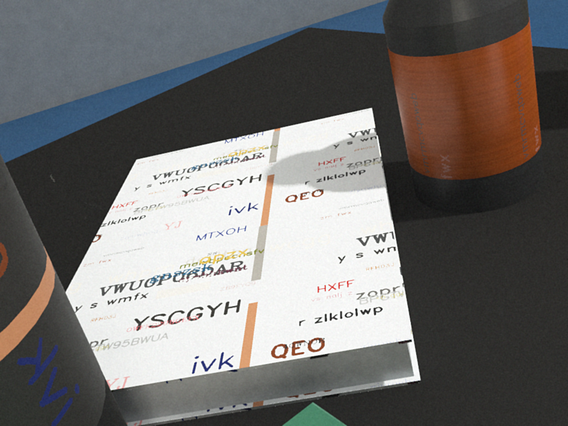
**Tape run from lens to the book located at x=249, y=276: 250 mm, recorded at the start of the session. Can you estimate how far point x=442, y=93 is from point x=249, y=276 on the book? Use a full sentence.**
The Euclidean distance from point x=249, y=276 on the book to point x=442, y=93 measures 94 mm.

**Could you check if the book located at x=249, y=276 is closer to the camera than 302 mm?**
Yes

